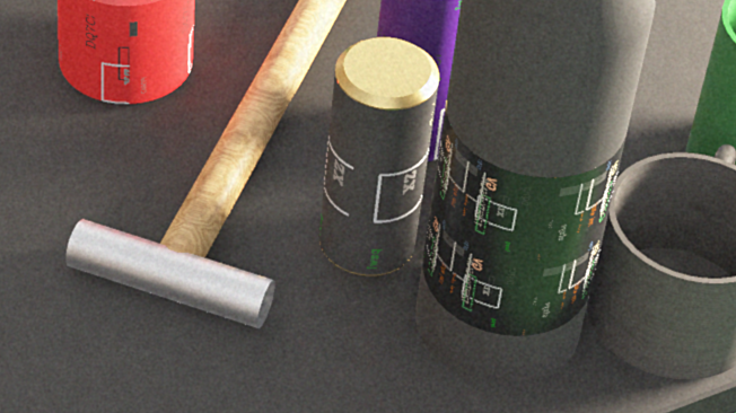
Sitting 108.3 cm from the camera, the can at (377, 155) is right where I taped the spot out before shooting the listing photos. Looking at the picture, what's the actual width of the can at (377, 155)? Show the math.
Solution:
Depth = 108.3 cm (given)
Edge pixels: (327, 150), (426, 162)
Apparent span = √((426 − 327)² + (162 − 150)²) = 100 px
Focal length ≈ 2080 px
True span = depth × apparent span / focal length = 108.3 × 100 / 2080 = 5.2 cm
